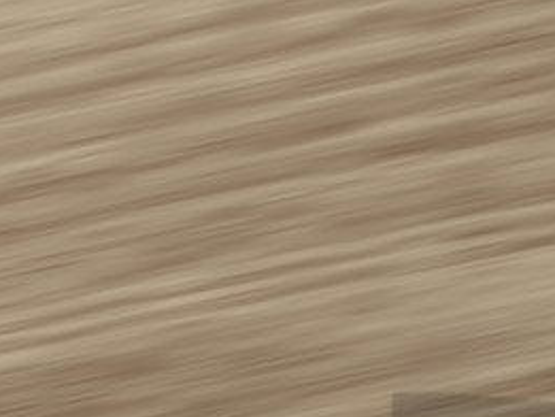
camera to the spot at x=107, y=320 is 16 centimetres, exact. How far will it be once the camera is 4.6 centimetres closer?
11.4 centimetres

